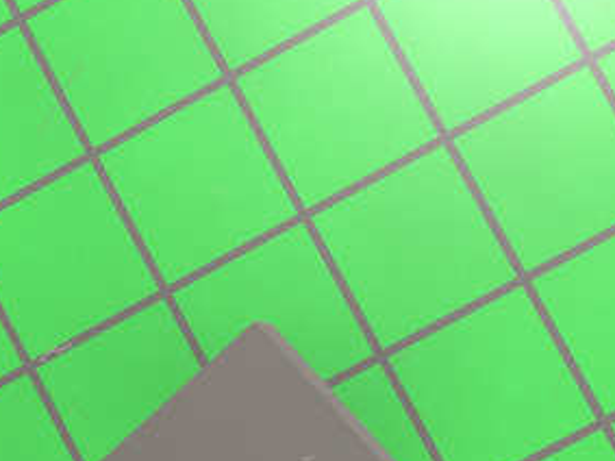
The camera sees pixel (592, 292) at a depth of 19.6cm.
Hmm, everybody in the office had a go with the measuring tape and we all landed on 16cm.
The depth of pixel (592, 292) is 16cm.
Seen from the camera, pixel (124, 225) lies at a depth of 16.3cm.
